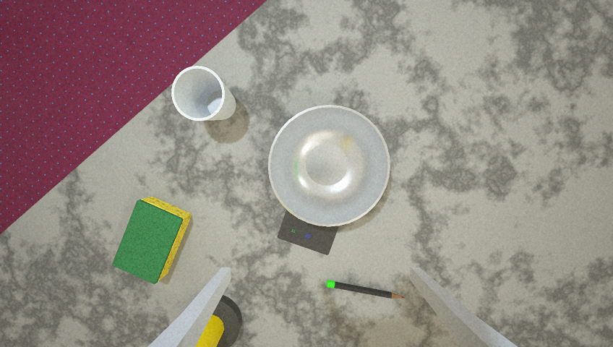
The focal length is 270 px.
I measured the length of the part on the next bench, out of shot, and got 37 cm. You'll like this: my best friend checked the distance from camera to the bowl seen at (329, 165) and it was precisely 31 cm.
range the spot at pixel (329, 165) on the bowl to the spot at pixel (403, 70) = 13.5 cm.
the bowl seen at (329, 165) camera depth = 31 cm.
